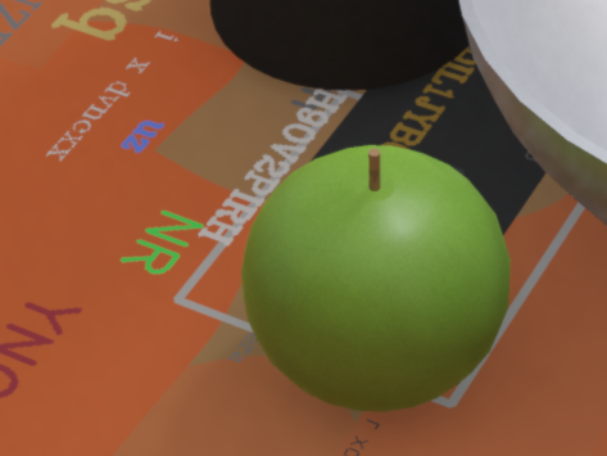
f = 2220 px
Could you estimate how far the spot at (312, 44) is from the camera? Approximately 571 mm
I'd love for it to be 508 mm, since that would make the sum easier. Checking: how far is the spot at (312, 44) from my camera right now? Approximately 571 mm
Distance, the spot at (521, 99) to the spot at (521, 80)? Approximately 57 mm
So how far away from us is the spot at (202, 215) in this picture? Approximately 553 mm
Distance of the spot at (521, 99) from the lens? Approximately 483 mm
